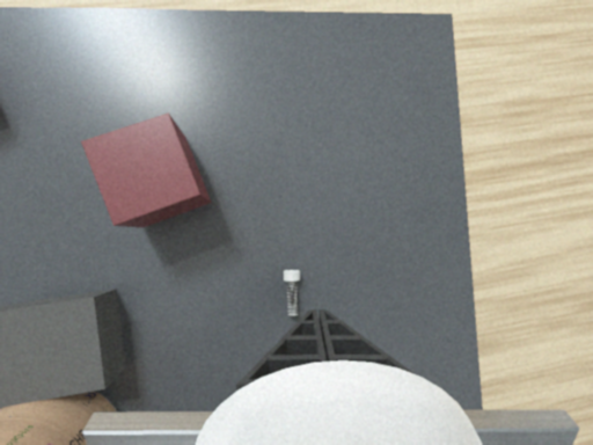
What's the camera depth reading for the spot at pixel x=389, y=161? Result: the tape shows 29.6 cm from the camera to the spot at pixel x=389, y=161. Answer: The z-distance from the camera to the spot at pixel x=389, y=161 is 29.6 cm.
